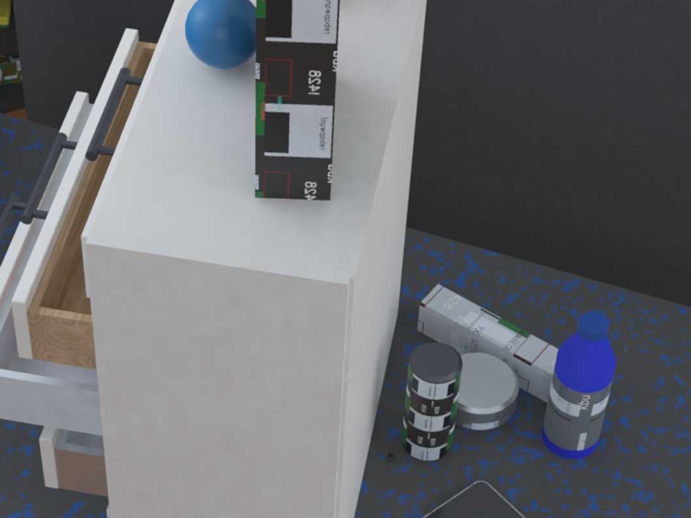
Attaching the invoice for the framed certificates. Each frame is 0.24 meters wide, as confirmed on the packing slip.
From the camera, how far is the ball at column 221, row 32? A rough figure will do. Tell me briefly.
Around 1.5 meters.

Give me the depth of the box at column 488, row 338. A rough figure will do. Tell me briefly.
The box at column 488, row 338 sits about 1.9 meters away.

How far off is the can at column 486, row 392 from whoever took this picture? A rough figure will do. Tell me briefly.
About 1.9 meters from the camera.

